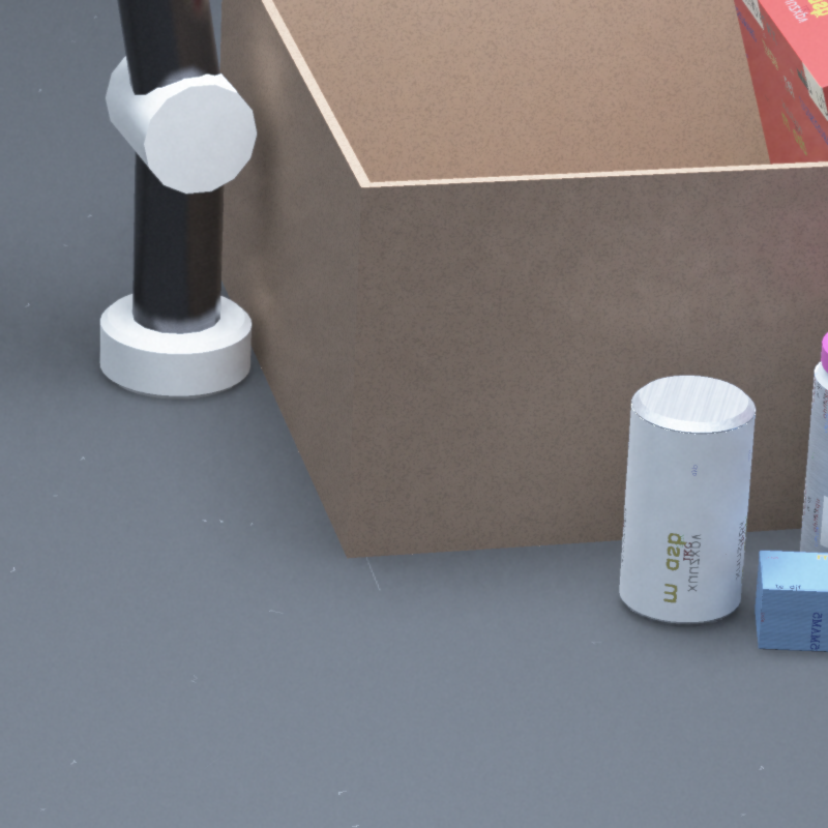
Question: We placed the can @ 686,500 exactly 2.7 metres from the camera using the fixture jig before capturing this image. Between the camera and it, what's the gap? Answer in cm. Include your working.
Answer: Distance from the camera = 270.0 cm (given)
So the depth is 270.0 cm.
